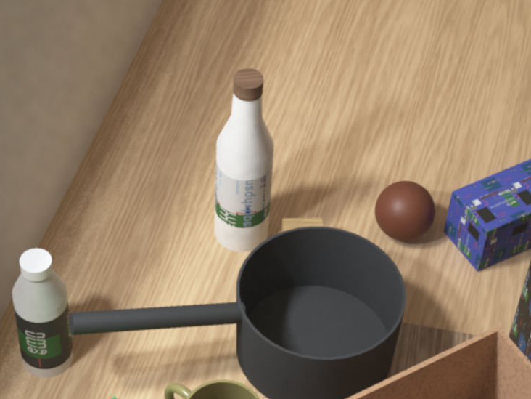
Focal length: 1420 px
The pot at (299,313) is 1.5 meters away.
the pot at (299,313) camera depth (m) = 1.5
